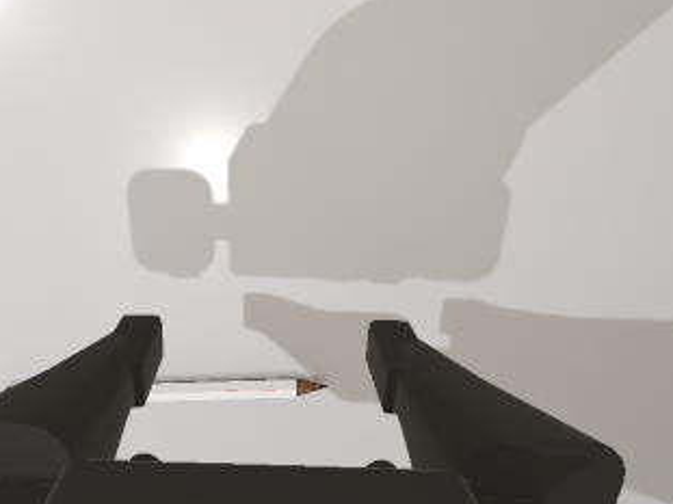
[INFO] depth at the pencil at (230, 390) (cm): 16.1
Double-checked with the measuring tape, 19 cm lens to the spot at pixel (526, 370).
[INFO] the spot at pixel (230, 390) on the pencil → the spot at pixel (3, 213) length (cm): 10.6
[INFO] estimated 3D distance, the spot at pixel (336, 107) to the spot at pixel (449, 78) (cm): 3.5
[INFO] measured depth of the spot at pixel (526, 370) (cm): 19
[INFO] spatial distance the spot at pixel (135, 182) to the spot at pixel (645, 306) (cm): 18.5
